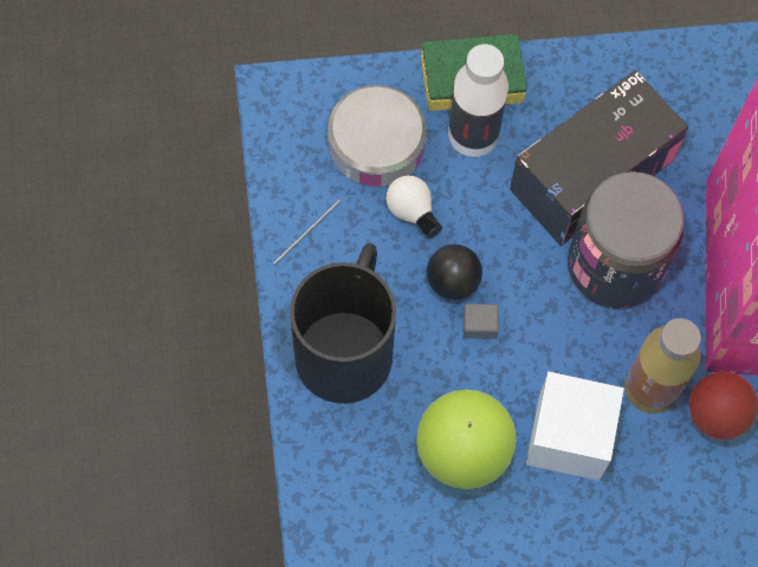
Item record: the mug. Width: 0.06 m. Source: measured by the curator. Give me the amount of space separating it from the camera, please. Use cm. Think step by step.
Actual size = 6.0 cm (from the question)
Endpoints: (292, 330), (395, 319)
Size in pixels = √((395 - 292)² + (330 - 319)²) = 104 px
Focal length ≈ 1590 px
Distance = focal length · actual size / size in pixels = 1590 · 6.0 / 104 = 91.7 cm
